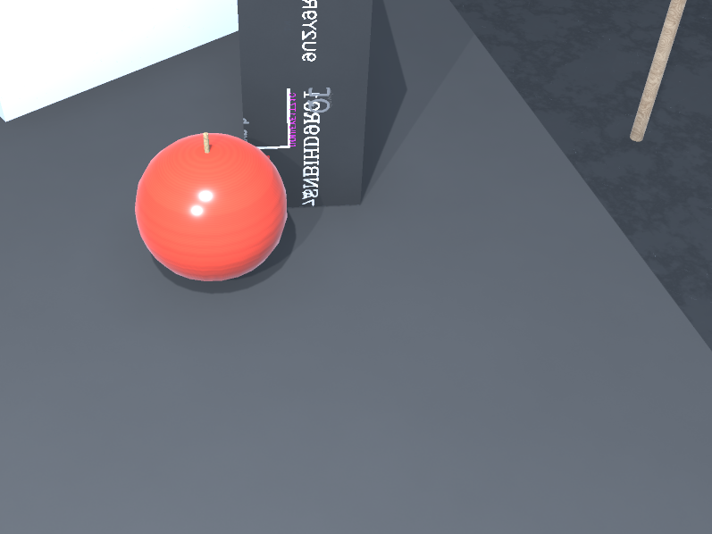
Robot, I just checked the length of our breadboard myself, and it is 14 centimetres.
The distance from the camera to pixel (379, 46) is 63 centimetres.
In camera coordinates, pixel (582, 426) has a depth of 40.4 centimetres.
